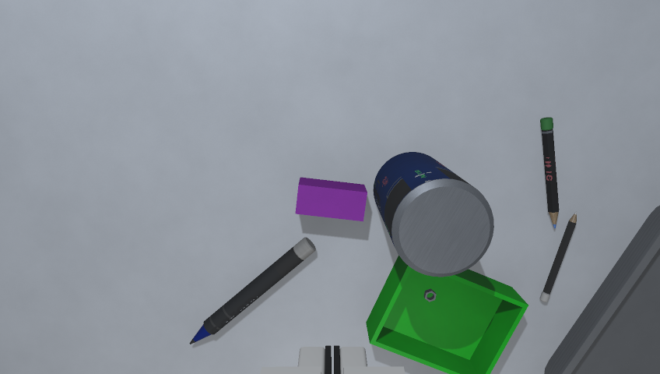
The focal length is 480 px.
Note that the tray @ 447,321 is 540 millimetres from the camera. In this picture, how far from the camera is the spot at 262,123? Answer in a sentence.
The camera is 491 millimetres from the spot at 262,123.
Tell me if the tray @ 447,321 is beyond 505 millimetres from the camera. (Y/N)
Y
